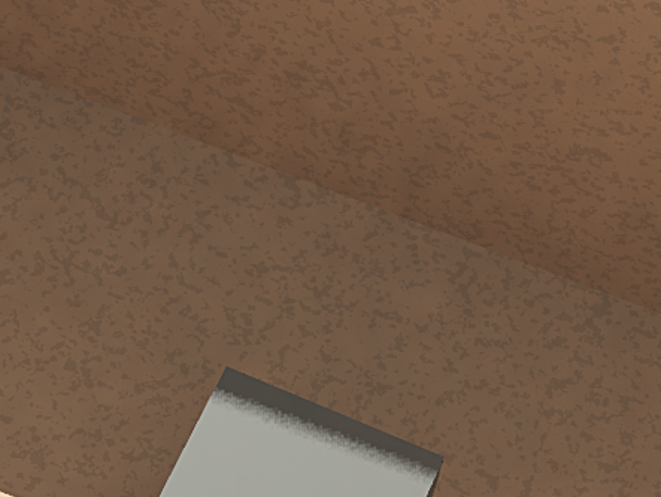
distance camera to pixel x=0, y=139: 31.6 inches.
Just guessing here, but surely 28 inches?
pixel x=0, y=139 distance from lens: 31.6 inches.
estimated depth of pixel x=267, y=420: 28.2 inches.
